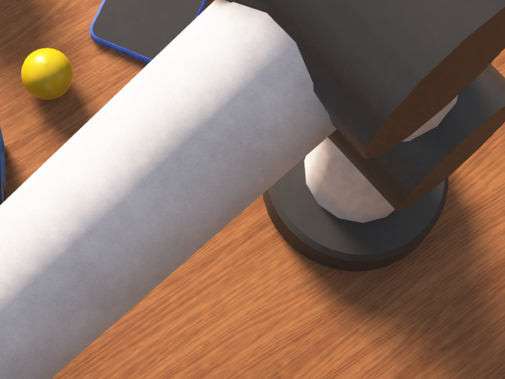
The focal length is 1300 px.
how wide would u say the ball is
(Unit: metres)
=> Maybe 0.039 m.
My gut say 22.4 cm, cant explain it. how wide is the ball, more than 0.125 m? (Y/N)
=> N
